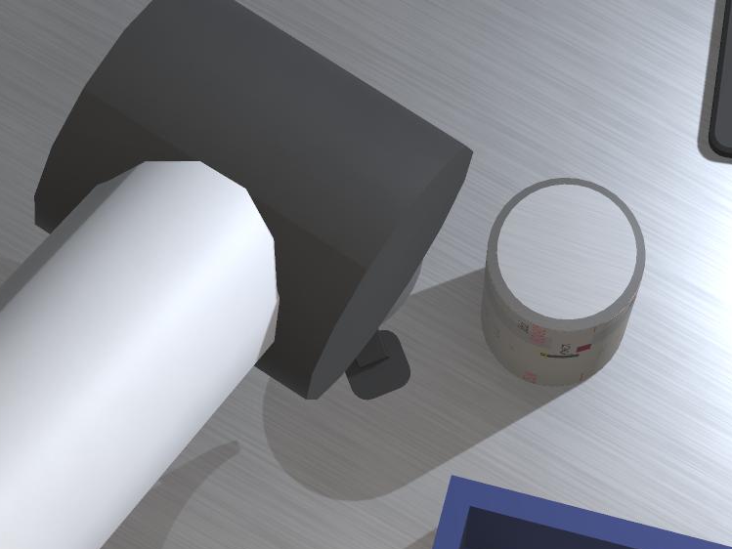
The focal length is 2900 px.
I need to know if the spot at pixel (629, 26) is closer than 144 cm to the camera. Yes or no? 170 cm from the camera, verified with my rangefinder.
No
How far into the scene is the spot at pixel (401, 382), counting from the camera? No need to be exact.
149 cm
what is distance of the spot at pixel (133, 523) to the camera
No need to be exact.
163 cm
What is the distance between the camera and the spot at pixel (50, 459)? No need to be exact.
108 cm
